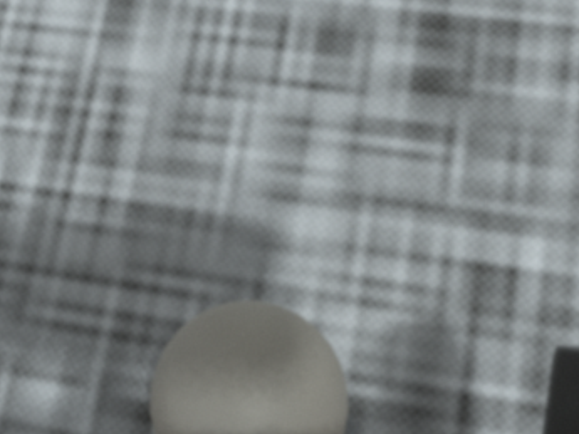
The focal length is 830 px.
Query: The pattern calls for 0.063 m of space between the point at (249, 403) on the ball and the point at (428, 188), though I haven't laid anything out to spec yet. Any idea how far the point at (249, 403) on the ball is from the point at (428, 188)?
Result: The distance is about 0.074 m.
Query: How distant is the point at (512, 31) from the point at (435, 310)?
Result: approx 0.071 m
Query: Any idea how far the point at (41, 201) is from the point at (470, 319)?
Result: Somewhere around 0.106 m.
